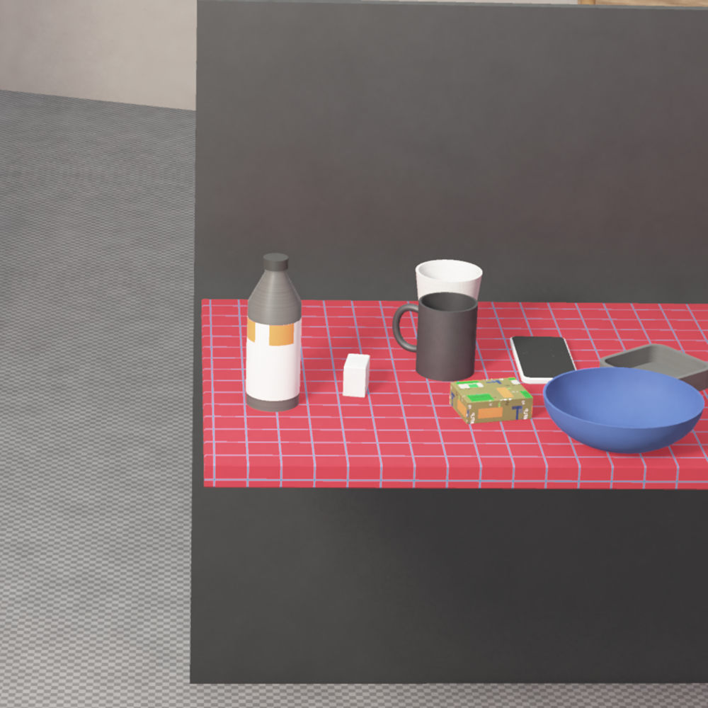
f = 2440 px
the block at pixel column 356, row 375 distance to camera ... 9.9 feet
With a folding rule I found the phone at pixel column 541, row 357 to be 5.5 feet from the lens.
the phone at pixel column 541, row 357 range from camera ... 5.5 feet
